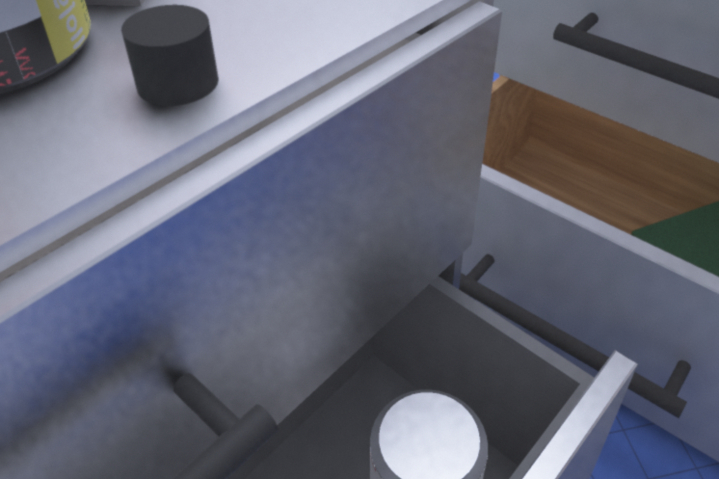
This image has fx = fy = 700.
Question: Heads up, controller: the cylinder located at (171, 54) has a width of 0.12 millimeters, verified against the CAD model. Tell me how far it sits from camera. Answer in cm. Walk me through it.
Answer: 0.12 millimeters can't be right, so I'll go by the picture.
Real size ~ 2.5 cm
Endpoints: (129, 62), (213, 47)
Size in pixels = sqrt((213 - 129)**2 + (62 - 47)**2) = 85 px
Distance from the camera = focal length * real size / size in pixels = 700 * 2.5 / 85 = 20.6 cm
